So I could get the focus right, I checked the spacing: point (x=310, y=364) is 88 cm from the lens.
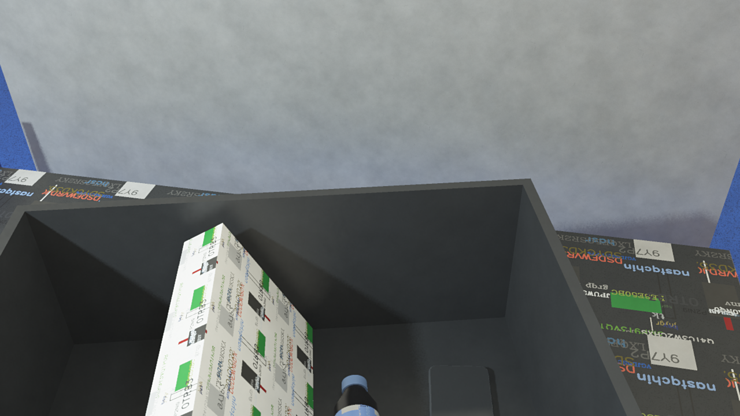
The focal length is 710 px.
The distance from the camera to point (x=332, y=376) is 90.4 cm.
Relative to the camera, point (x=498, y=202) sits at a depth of 86.9 cm.
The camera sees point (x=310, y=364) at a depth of 88 cm.
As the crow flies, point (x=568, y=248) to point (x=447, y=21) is 40.6 cm.
